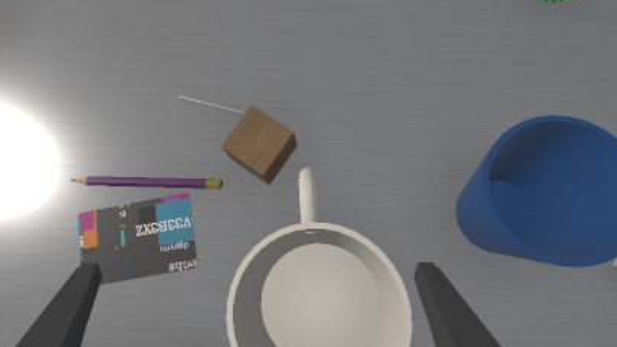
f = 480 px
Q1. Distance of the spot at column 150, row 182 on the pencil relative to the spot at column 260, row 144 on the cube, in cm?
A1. roughly 9.2 centimetres

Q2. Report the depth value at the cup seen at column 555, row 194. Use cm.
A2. roughly 30.7 centimetres

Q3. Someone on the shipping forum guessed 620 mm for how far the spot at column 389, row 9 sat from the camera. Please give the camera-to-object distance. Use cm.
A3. roughly 37.3 centimetres

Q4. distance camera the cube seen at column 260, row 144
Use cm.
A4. roughly 31.7 centimetres

